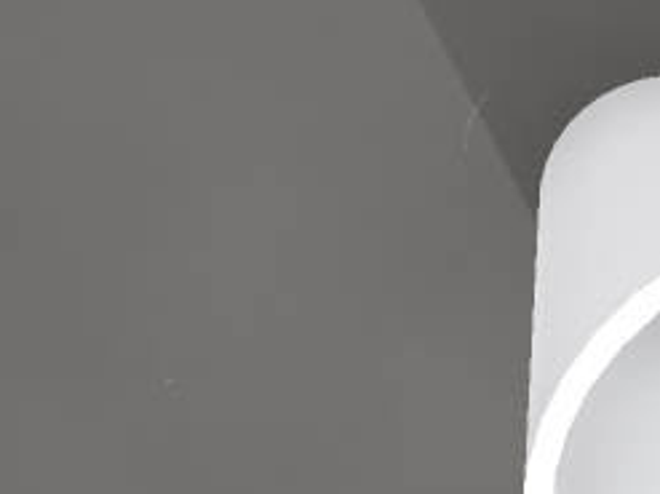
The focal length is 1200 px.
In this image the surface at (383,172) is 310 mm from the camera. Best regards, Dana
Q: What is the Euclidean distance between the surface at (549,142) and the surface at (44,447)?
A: 167 mm
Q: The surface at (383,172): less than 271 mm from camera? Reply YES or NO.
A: NO
